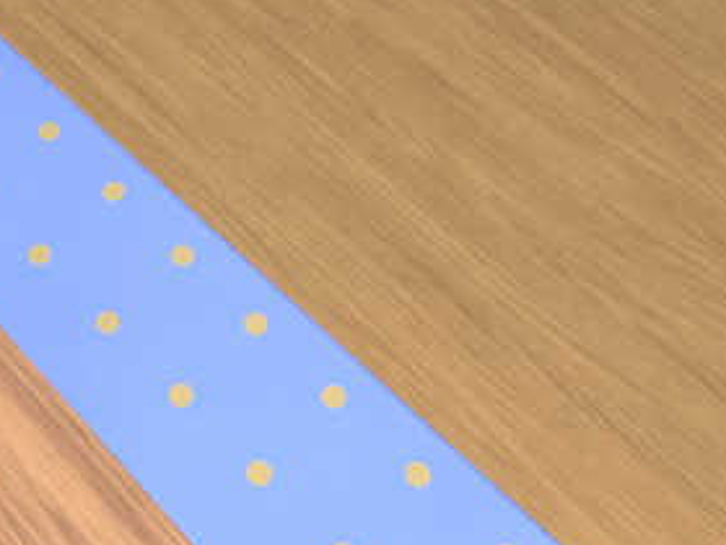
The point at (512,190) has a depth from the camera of 4.3 ft.
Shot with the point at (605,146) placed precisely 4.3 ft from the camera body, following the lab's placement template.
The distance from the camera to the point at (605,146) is 4.3 ft.
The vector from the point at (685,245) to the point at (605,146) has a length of 0.5 ft.
